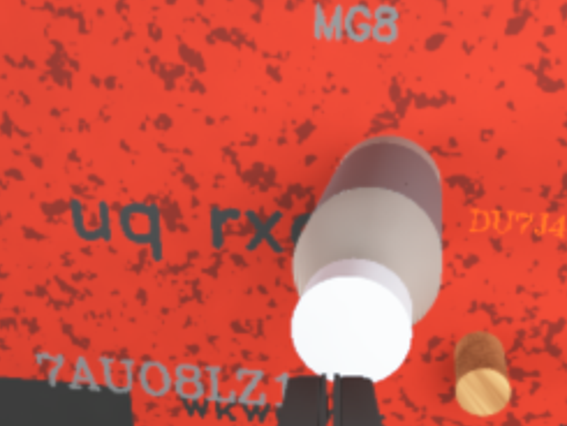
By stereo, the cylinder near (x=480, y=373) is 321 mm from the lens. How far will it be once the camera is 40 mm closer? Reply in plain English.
That would be 281 mm.
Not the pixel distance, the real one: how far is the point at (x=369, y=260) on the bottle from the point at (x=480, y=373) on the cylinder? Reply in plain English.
Straight-line distance, the point at (x=369, y=260) on the bottle to the point at (x=480, y=373) on the cylinder: 137 mm.
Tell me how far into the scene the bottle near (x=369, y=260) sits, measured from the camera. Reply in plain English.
The z-distance from the camera to the bottle near (x=369, y=260) is 215 mm.
